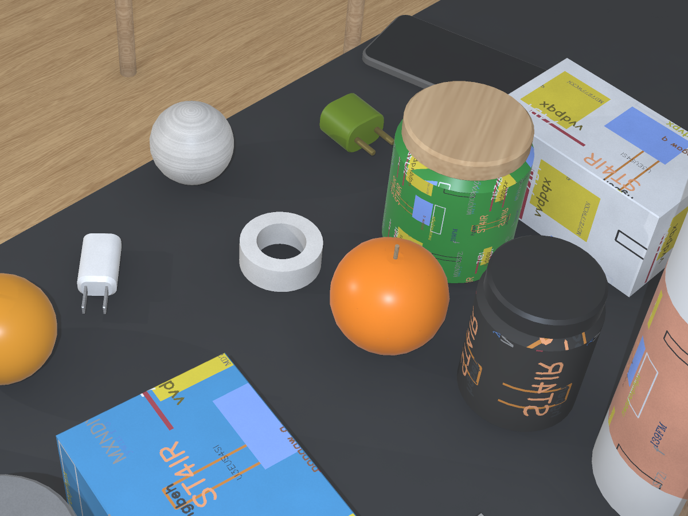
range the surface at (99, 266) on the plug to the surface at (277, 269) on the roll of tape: 110 mm.
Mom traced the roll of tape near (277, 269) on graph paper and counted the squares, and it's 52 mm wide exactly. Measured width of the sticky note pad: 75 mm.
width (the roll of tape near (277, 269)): 52 mm.
